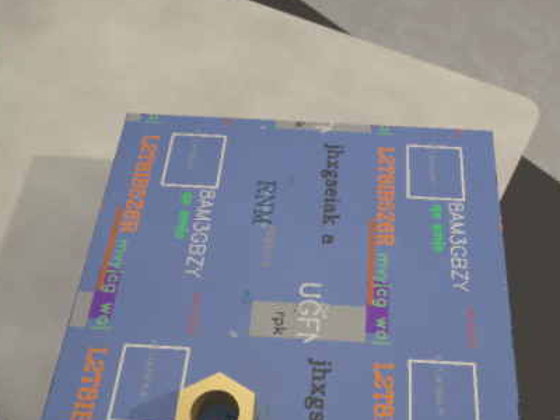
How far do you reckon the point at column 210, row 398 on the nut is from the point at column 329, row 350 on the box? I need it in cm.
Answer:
4.8 cm.
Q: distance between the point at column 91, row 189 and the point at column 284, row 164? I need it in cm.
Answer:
10.6 cm.
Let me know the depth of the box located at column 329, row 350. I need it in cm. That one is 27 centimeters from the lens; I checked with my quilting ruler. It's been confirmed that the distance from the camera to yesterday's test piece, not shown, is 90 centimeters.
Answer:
27 cm.
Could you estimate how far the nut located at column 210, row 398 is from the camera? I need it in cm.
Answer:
25.3 cm.
